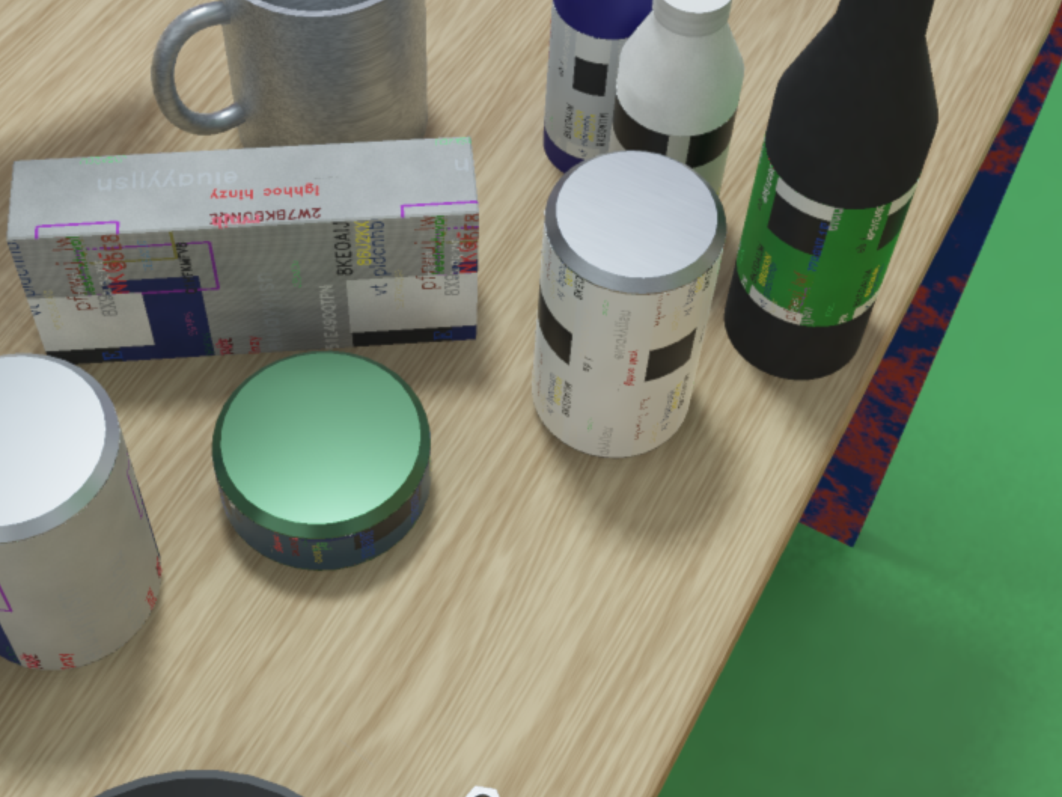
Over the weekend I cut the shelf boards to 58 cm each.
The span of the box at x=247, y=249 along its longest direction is 17.9 cm.
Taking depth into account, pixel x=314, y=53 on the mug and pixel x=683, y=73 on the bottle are 15.3 cm apart.
